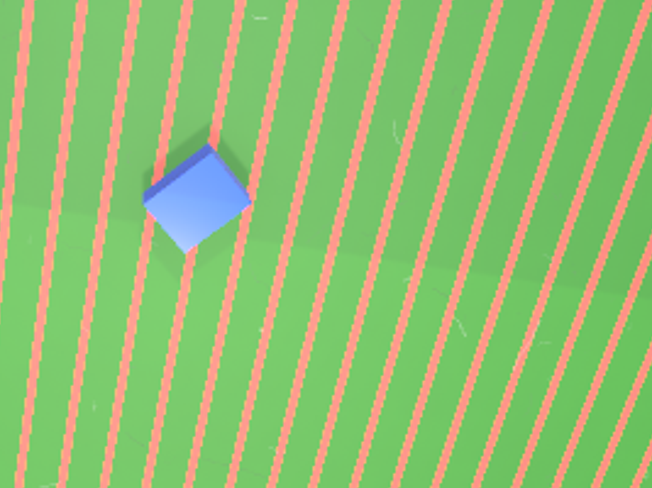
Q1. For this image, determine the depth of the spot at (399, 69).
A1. The distance between the lens and the spot at (399, 69) is 43.4 cm.

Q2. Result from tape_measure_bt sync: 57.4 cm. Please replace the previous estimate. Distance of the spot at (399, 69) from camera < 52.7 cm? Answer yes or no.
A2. no

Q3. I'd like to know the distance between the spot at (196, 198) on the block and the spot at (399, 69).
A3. From the spot at (196, 198) on the block to the spot at (399, 69) it is 12 cm.

